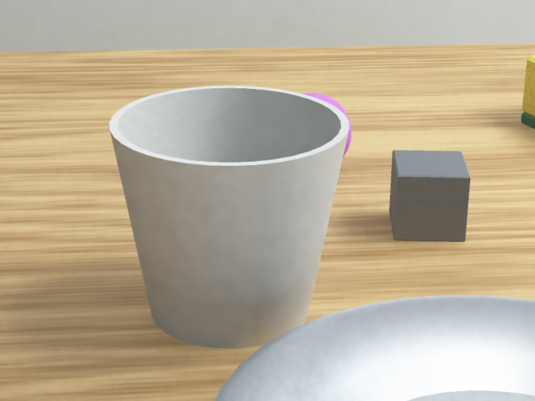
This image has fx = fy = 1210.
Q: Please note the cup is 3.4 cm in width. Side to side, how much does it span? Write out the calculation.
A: Actual size = 3.4 cm (from the question)
So the width is 3.4 cm.
